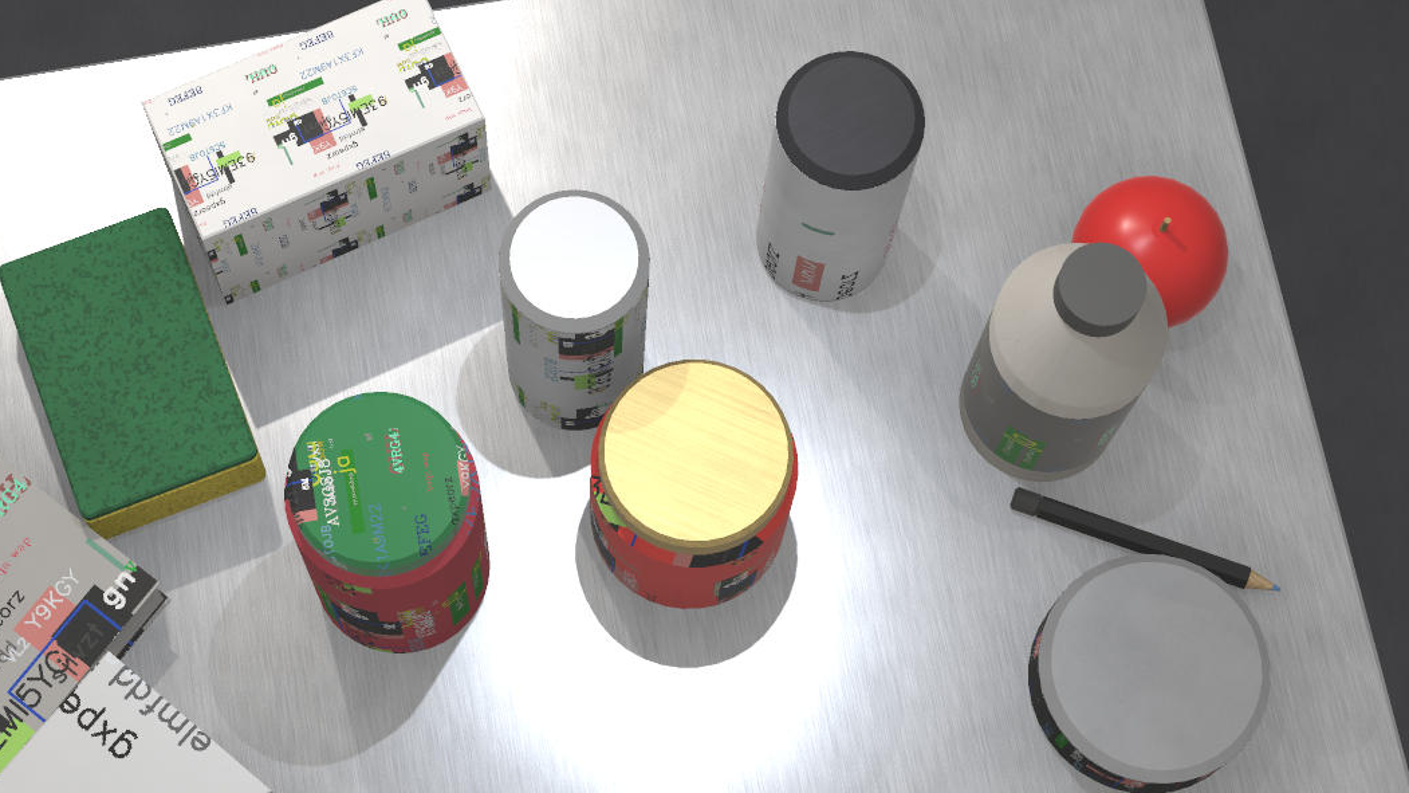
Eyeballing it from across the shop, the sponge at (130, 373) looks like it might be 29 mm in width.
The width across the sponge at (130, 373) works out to 70 mm.
